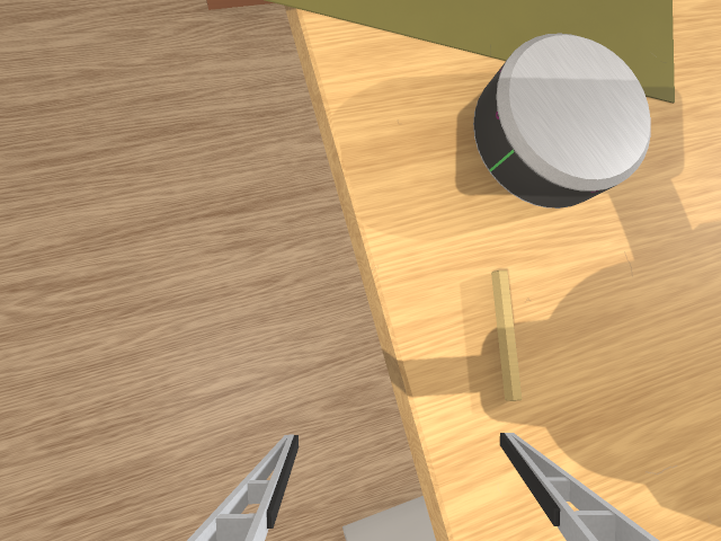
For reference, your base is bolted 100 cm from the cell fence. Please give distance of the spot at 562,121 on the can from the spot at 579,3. 11.6 cm.
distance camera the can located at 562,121 21.7 cm.
